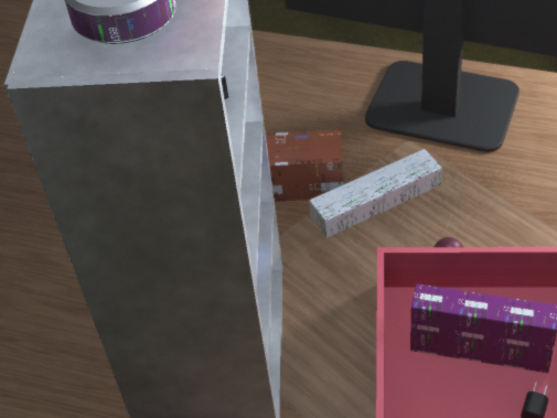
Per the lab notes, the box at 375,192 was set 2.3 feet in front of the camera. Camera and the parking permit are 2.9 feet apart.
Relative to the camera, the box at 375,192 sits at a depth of 2.3 feet.
